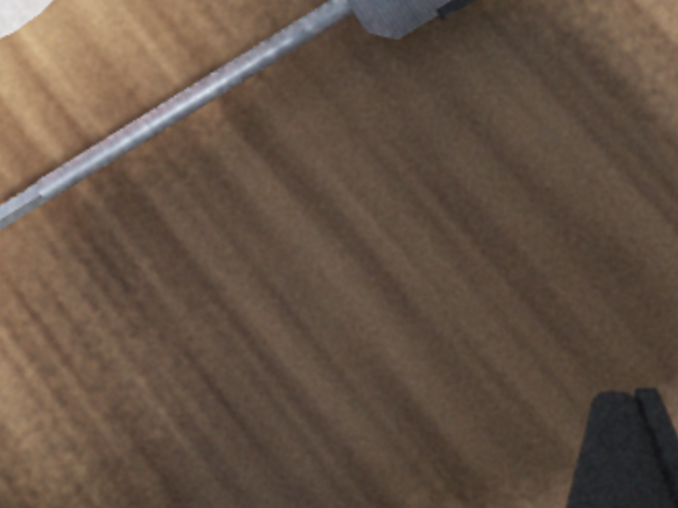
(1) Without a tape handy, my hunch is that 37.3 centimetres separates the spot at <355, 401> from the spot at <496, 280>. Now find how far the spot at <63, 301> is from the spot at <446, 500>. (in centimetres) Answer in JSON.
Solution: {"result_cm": 6.8}
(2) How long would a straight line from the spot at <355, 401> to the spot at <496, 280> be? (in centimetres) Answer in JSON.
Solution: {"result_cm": 2.8}
